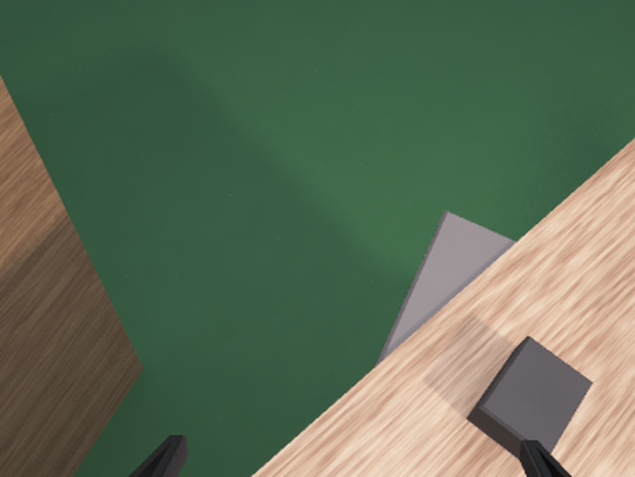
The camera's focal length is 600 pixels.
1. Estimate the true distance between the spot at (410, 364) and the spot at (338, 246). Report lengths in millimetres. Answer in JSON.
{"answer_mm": 868}
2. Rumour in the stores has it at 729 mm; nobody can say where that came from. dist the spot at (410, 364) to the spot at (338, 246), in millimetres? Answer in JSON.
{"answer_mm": 868}
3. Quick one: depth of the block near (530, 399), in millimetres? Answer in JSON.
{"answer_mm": 266}
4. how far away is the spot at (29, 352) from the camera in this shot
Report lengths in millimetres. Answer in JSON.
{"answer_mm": 660}
